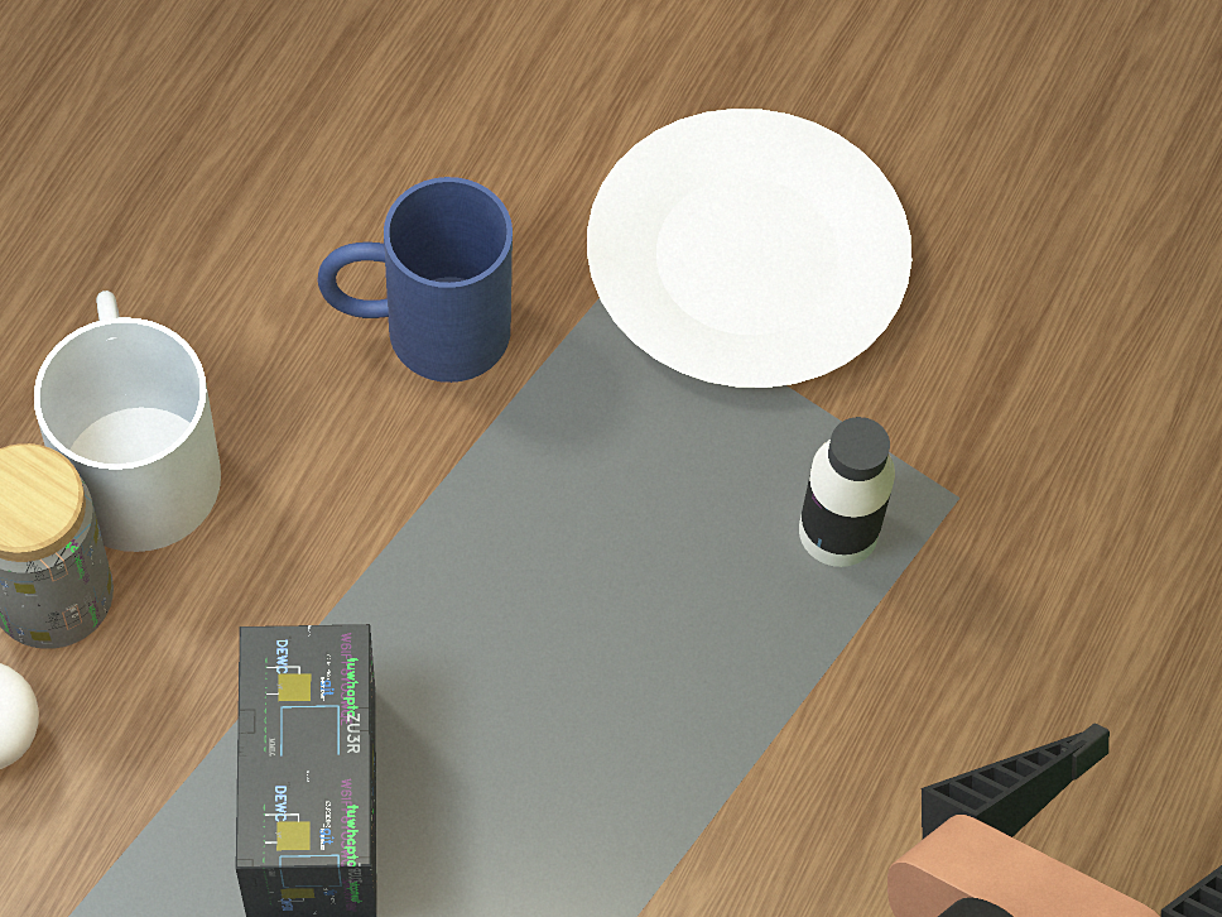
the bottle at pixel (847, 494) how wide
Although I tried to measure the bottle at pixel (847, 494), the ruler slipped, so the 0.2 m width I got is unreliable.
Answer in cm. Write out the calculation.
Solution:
Depth ≈ 153.2 cm
Edge pixels: (808, 481), (887, 501)
Size in the image = √((887 - 808)² + (501 - 481)²) = 81 px
Focal length ≈ 3000 px
True size = depth × size in the image / focal length = 153.2 × 81 / 3000 = 4.1 cm
